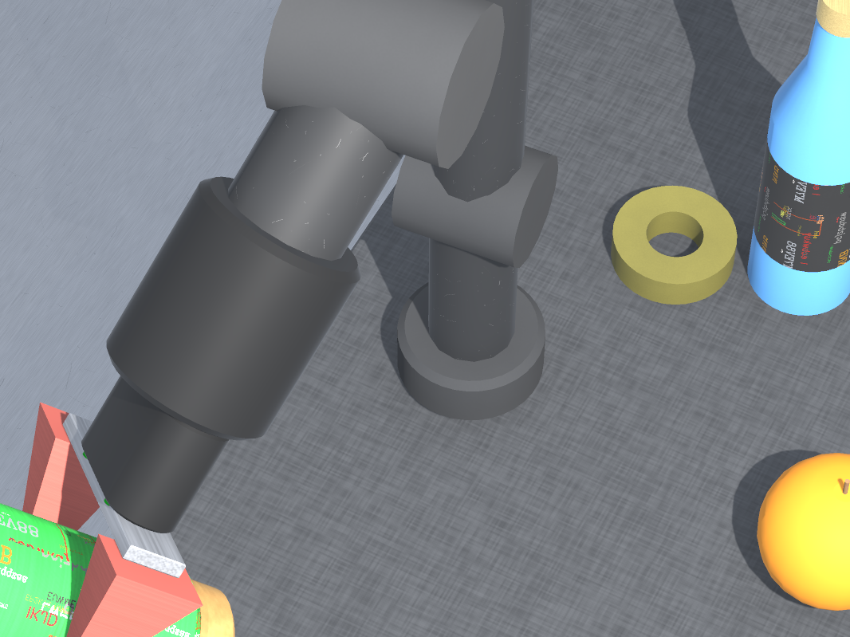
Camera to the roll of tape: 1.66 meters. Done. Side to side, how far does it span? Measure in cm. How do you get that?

Distance = 166.0 cm (as stated)
Edges: (612, 239), (735, 250)
Size in the image = √((735 - 612)² + (250 - 239)²) = 123 px
Focal length ≈ 3000 px
Real size = distance × size in the image / focal length = 166.0 × 123 / 3000 = 6.8 cm
